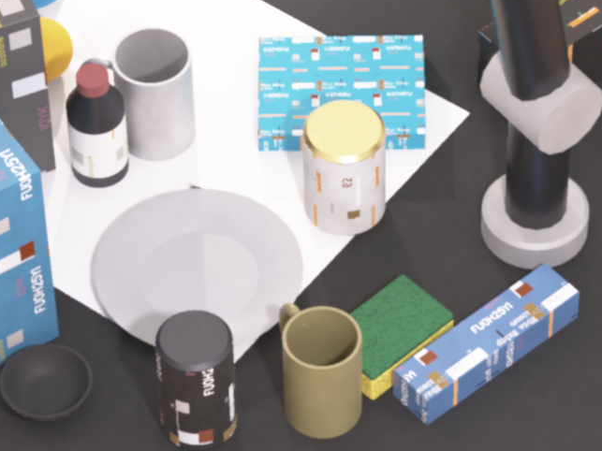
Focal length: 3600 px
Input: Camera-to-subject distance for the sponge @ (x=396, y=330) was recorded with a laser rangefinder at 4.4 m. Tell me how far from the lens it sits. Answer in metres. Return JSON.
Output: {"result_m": 4.4}
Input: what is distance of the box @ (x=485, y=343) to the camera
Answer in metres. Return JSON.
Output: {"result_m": 4.38}
